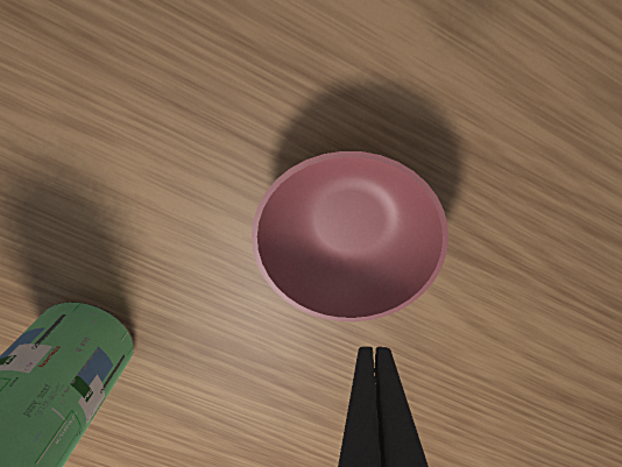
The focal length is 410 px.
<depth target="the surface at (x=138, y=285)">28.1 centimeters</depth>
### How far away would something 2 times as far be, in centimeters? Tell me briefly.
Going by the figure you gave, it's 56.2 centimeters.

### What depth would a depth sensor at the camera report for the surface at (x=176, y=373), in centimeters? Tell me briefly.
The camera is 31.9 centimeters from the surface at (x=176, y=373).

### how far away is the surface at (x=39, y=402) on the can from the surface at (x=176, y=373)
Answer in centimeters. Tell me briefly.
Straight line: 10.3 centimeters.

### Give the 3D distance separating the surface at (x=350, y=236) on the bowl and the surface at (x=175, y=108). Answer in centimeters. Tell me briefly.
Straight line: 12.1 centimeters.

